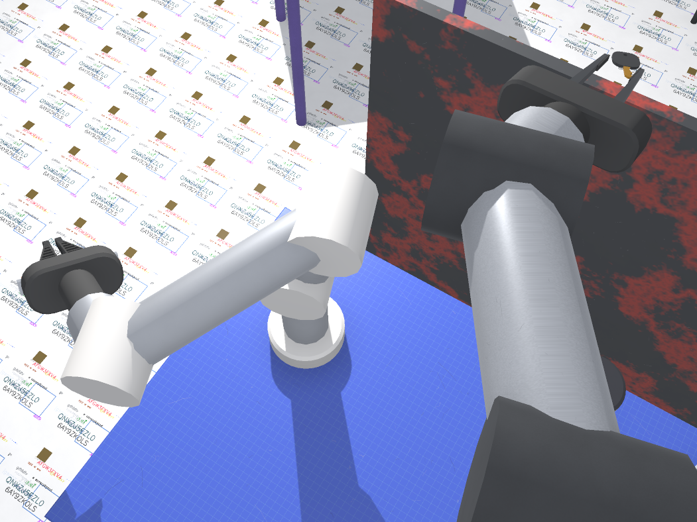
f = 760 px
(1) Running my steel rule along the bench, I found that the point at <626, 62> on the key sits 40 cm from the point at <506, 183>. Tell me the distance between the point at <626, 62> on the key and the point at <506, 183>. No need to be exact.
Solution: I get 40 cm.
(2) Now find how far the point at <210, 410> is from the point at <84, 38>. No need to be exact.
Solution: It comes to 209 cm.
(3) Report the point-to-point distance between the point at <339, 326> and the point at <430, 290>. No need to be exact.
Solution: Straight line: 20 cm.
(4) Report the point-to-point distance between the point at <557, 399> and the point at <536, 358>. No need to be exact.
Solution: I get 4 cm.
